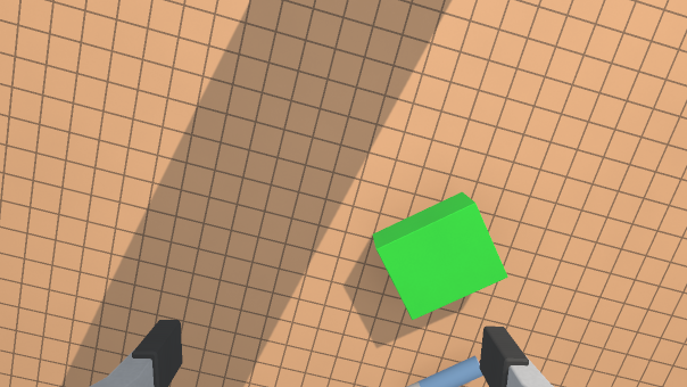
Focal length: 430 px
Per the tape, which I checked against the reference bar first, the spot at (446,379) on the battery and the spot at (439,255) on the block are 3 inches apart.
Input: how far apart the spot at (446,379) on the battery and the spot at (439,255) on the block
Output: 3 inches
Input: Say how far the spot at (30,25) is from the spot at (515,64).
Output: 8.7 inches
